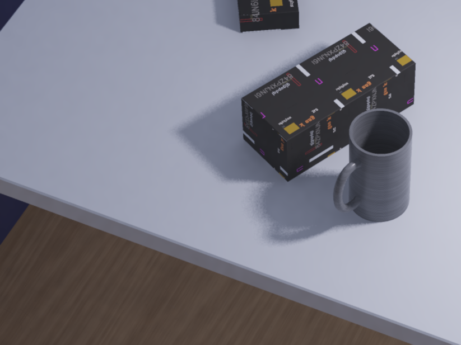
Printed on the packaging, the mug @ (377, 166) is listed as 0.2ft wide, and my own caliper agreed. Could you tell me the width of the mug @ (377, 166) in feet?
It's 0.2ft, as stated.

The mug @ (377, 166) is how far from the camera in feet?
6.1ft from the camera.

